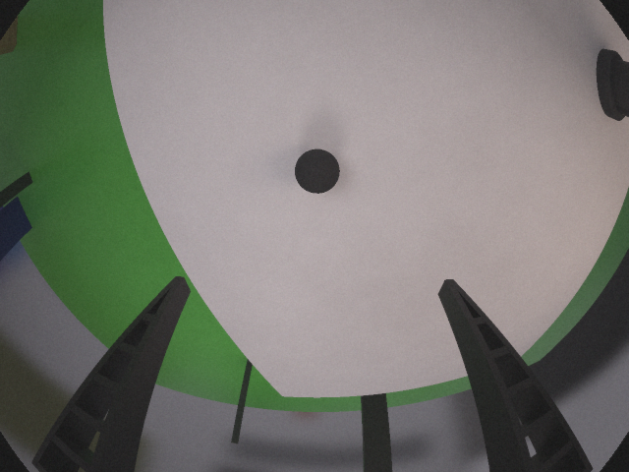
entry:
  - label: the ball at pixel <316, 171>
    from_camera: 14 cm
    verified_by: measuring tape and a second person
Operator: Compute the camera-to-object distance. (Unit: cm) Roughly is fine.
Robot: 14 cm
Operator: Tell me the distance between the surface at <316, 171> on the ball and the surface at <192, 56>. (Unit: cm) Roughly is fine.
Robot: 13 cm
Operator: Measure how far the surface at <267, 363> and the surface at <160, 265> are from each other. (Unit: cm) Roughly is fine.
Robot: 129 cm
